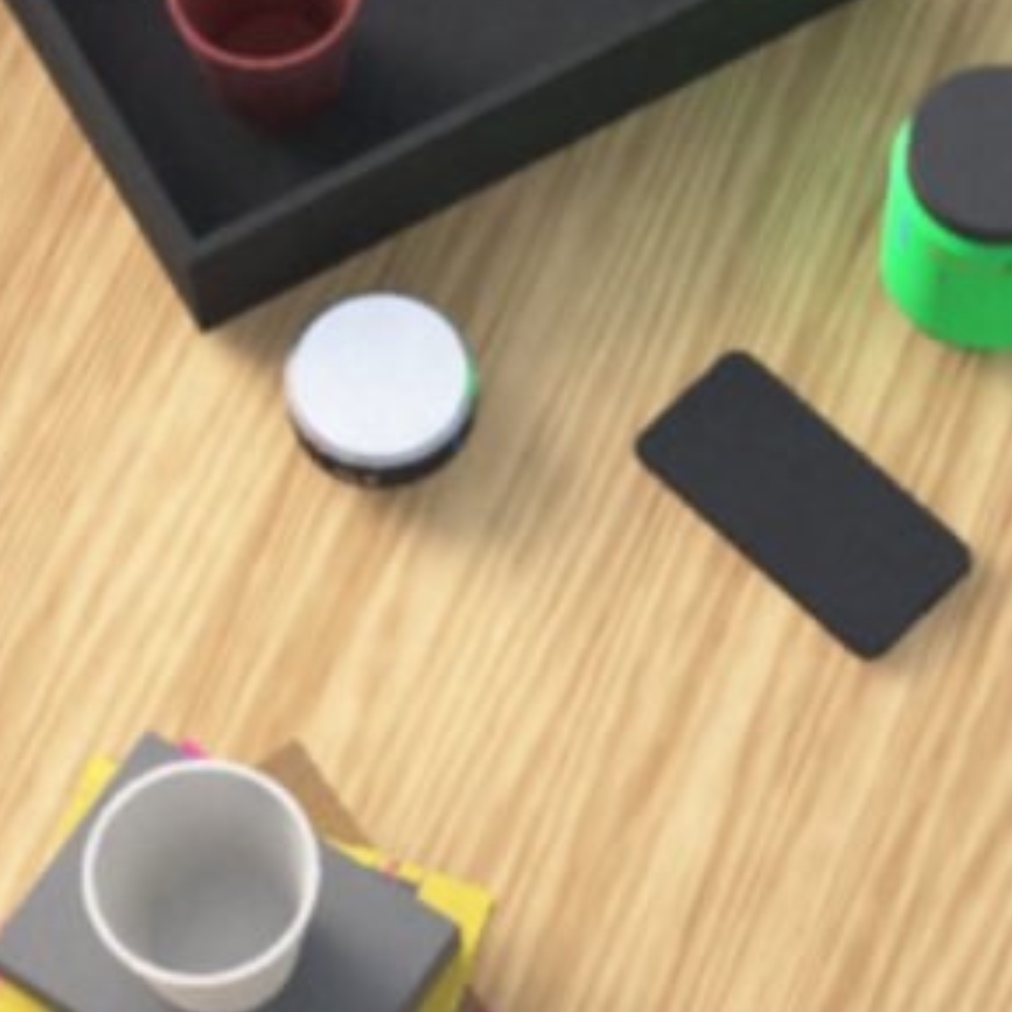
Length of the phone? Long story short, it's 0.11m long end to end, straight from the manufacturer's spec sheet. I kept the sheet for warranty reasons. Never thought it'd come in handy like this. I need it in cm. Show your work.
Physical size = 11.0 cm (as stated)
No estimate is needed, so the answer is 11.0 cm.
